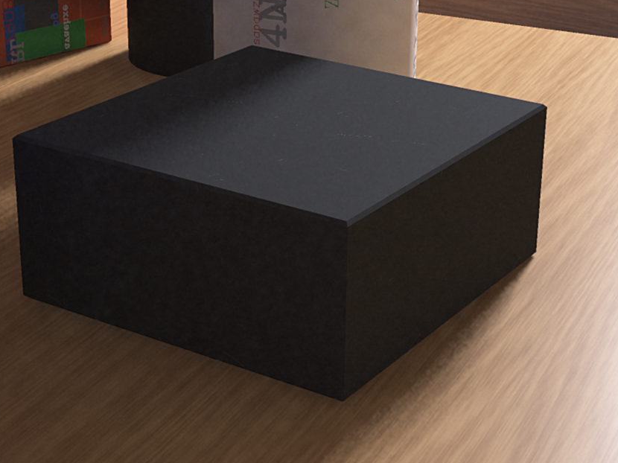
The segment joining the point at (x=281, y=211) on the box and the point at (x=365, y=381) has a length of 0.042 metres.
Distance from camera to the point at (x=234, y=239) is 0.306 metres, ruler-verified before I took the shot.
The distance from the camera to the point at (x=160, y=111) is 0.349 metres.
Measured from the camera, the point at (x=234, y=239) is 0.306 metres away.
